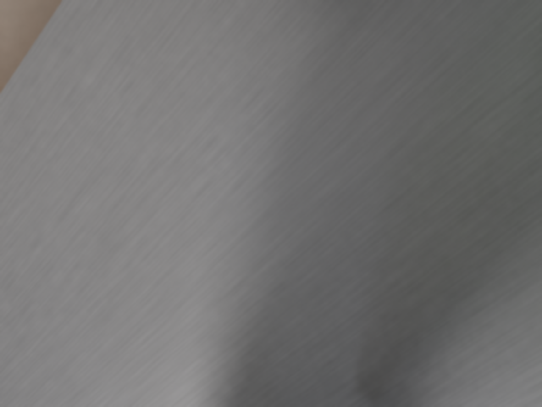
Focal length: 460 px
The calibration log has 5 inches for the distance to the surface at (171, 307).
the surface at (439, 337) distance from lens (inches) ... 3.8
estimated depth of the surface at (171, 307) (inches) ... 5
